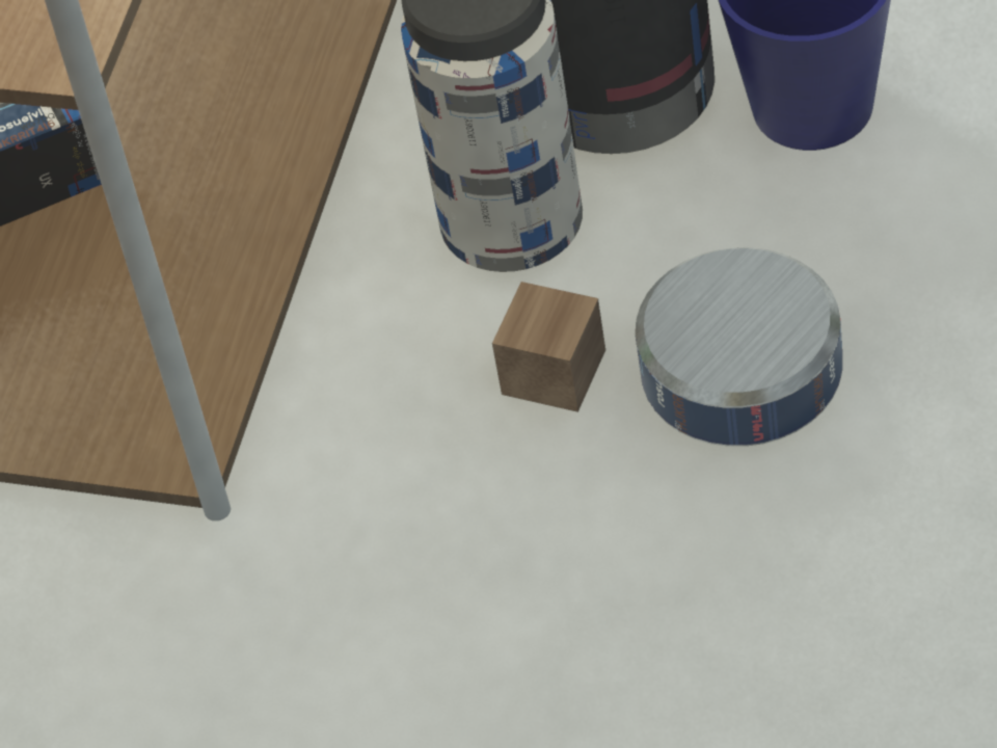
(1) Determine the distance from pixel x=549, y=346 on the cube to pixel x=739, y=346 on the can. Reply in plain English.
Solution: As the crow flies, pixel x=549, y=346 on the cube to pixel x=739, y=346 on the can is 0.08 m.
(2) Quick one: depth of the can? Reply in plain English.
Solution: The can sits 1.4 m from the camera.
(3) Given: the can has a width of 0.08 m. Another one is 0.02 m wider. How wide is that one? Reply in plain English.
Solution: That would be 0.1 m.
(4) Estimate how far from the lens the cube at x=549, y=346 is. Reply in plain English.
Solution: The depth at the cube at x=549, y=346 is 1.36 m.
